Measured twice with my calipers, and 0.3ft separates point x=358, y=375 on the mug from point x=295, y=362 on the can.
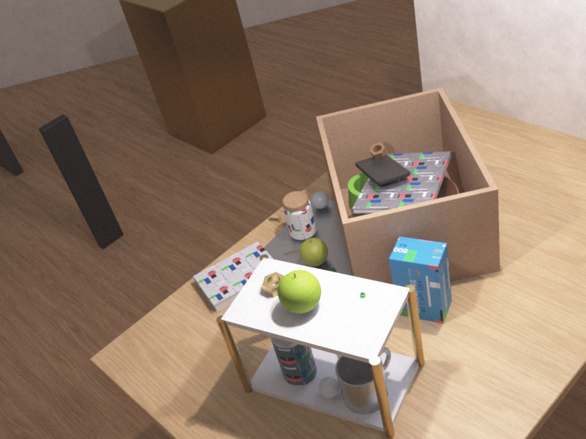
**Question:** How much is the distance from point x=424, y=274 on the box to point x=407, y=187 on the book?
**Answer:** 0.5ft

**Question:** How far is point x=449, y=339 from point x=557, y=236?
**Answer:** 0.9ft

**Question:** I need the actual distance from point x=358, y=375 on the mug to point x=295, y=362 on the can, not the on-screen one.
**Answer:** 0.3ft

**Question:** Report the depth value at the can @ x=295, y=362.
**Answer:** 3.1ft

